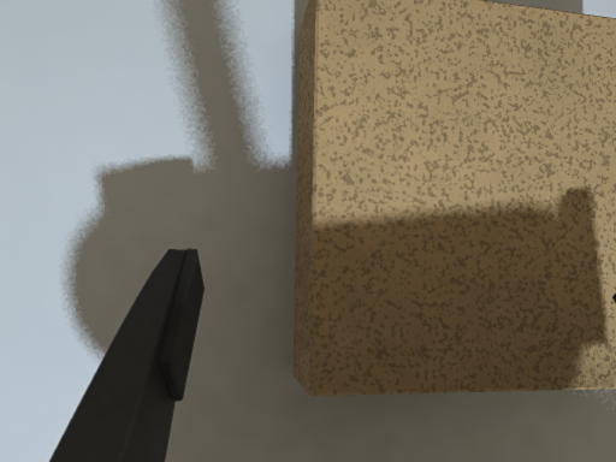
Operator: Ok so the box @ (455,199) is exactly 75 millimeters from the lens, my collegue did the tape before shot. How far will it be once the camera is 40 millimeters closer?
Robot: 35 millimeters
